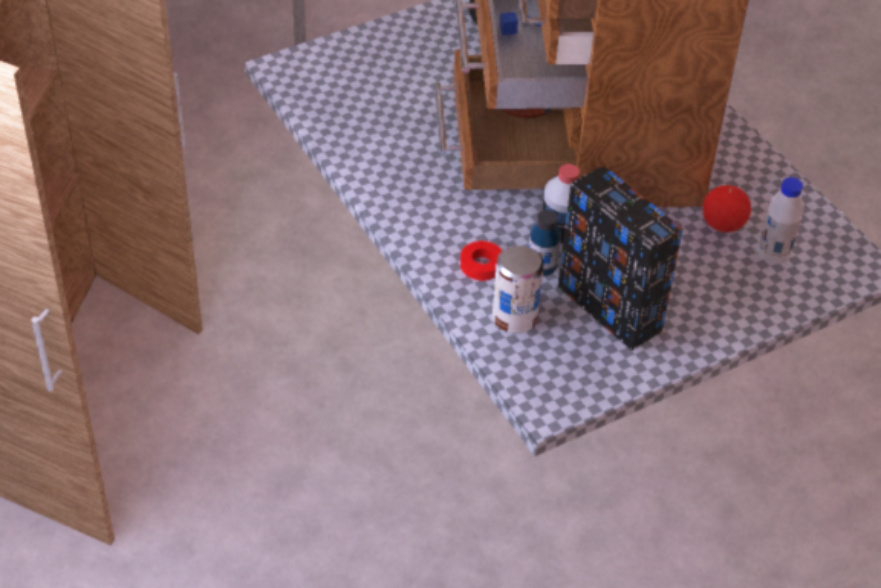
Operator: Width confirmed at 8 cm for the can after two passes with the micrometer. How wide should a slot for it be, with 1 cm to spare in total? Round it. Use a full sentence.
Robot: Going by the figure you gave, it's 9 cm.
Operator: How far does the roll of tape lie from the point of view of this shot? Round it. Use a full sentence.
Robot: Seen from the camera, the roll of tape lies at a depth of 294 cm.
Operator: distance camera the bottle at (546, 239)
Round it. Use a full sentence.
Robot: The z-distance from the camera to the bottle at (546, 239) is 286 cm.
